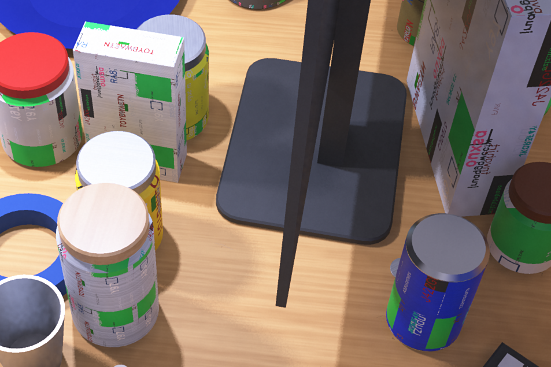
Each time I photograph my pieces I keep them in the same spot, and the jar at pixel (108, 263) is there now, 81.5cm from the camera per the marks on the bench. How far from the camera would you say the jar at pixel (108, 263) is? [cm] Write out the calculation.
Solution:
Distance ≈ 81.5 cm (your figure)
There's nothing to calculate: the depth is 81.5 cm.
